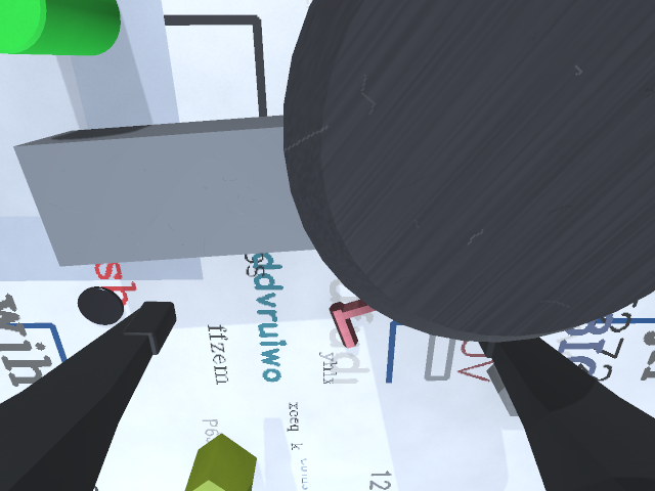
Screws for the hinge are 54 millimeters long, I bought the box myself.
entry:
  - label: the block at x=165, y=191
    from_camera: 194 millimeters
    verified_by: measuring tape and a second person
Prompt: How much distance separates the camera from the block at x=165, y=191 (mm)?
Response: 194

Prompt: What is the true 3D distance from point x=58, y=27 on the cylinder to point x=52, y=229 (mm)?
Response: 94

